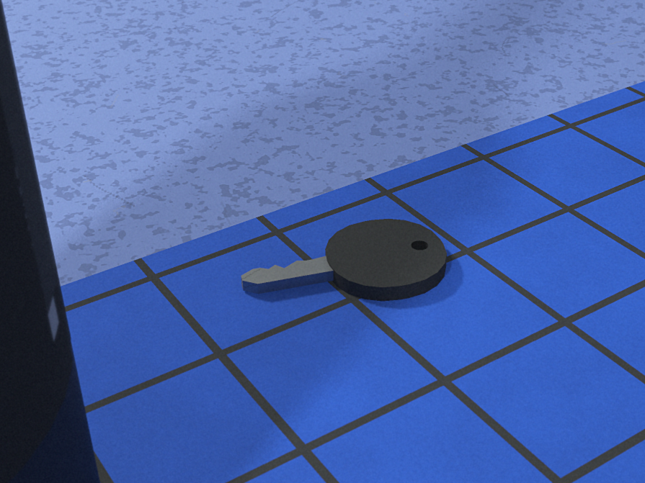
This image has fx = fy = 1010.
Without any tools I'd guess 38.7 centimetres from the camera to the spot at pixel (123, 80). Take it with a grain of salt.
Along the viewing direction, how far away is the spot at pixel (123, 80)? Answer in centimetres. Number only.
32.6
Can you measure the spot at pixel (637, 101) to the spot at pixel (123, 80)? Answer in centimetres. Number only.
16.1
